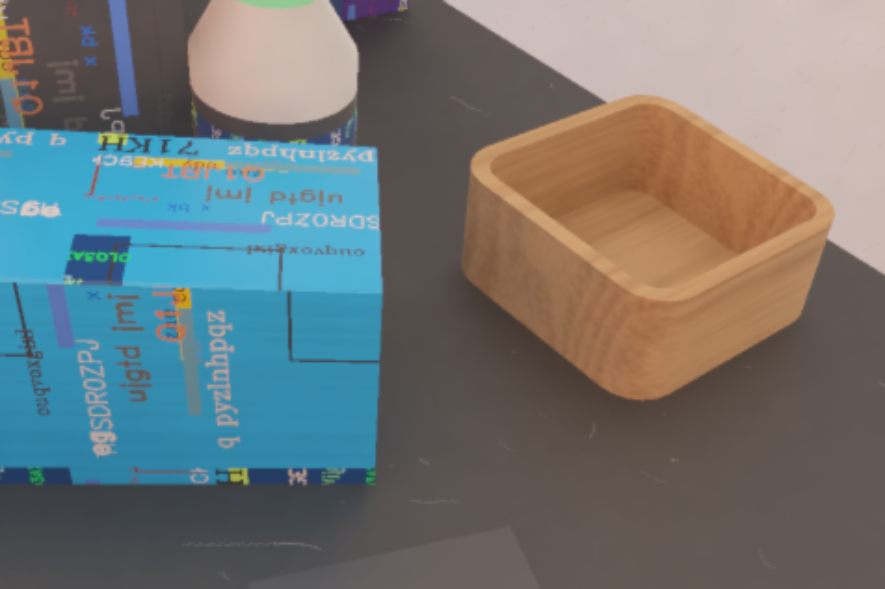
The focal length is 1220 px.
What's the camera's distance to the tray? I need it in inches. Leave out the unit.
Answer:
18
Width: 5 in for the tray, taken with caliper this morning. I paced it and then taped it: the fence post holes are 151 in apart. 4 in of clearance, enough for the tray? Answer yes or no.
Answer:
no
